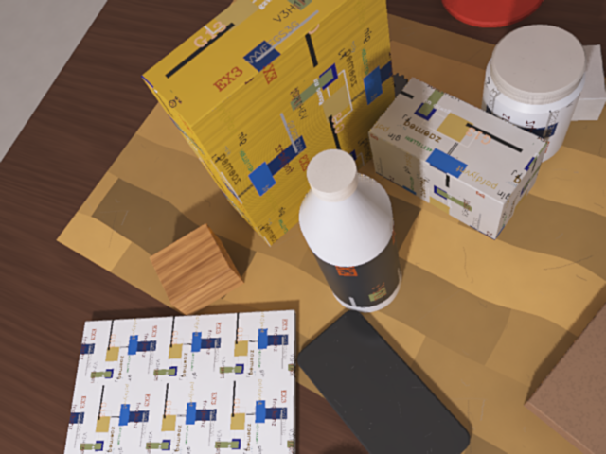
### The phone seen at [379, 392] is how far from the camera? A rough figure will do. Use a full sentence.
The phone seen at [379, 392] has a depth from the camera of 48 centimetres.

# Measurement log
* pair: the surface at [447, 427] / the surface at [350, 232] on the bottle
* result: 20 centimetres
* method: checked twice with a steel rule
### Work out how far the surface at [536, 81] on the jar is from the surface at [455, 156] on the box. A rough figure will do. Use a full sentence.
The vector from the surface at [536, 81] on the jar to the surface at [455, 156] on the box has a length of 9 centimetres.

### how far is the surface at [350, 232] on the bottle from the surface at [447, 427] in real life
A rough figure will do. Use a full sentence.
The Euclidean distance from the surface at [350, 232] on the bottle to the surface at [447, 427] measures 20 centimetres.

